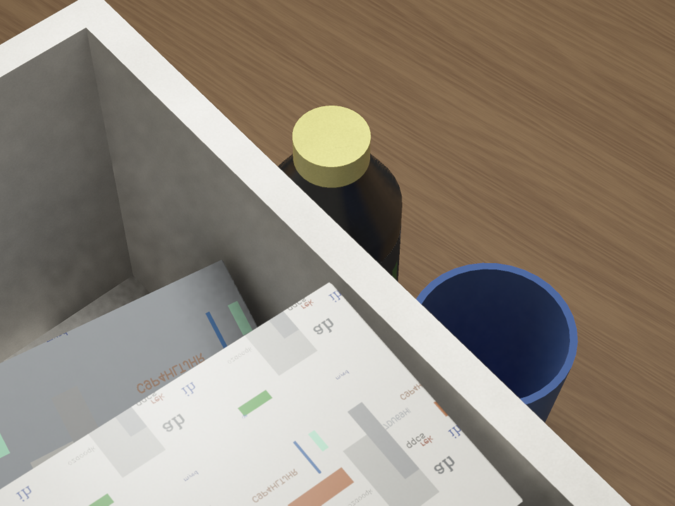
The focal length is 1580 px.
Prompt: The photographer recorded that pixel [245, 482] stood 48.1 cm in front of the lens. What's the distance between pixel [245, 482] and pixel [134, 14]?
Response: 40.5 cm

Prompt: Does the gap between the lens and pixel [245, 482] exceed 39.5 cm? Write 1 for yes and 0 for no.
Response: 1

